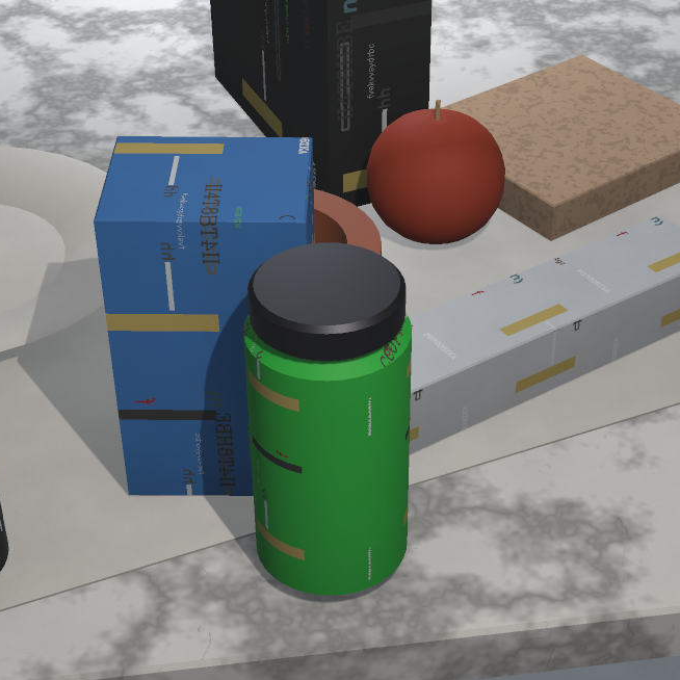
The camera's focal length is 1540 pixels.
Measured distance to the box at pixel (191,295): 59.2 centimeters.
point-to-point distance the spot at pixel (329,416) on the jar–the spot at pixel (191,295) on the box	8.4 centimeters
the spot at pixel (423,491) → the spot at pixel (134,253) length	16.6 centimeters
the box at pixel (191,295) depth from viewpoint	59.2 centimeters
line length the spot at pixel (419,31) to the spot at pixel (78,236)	20.5 centimeters
